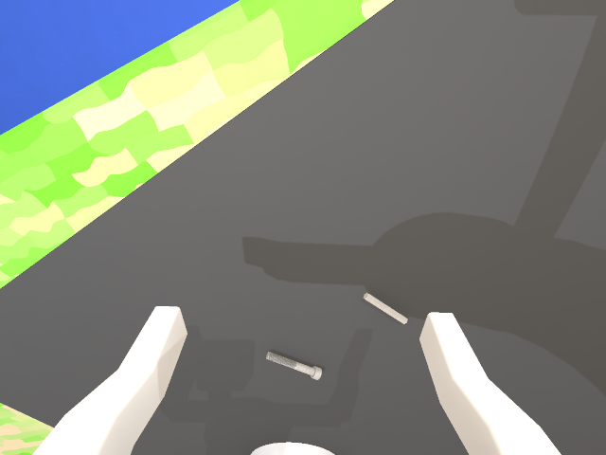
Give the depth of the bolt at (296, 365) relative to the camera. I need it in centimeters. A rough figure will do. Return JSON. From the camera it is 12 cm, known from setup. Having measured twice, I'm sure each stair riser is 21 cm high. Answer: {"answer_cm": 12}
